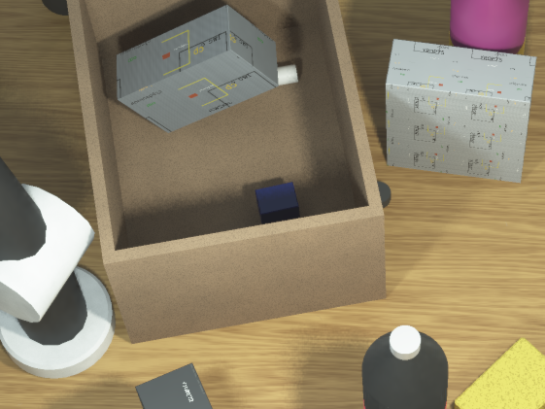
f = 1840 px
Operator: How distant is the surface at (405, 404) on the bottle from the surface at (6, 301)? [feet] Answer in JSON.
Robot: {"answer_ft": 1.5}
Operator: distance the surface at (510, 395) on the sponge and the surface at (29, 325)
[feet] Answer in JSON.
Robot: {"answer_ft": 1.8}
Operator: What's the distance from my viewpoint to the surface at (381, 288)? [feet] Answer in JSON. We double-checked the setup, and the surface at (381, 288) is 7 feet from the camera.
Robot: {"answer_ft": 7}
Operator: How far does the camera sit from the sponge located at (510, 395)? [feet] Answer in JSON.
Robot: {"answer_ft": 6.7}
